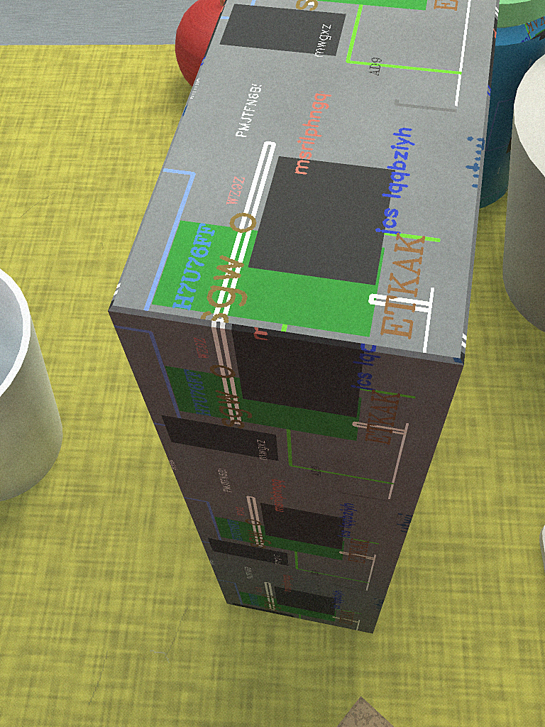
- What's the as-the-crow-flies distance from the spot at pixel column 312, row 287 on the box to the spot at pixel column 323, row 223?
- 0.6 inches
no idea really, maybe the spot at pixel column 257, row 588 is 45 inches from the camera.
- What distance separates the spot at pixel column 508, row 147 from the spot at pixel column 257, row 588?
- 10 inches
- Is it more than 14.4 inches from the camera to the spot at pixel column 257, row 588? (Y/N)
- N
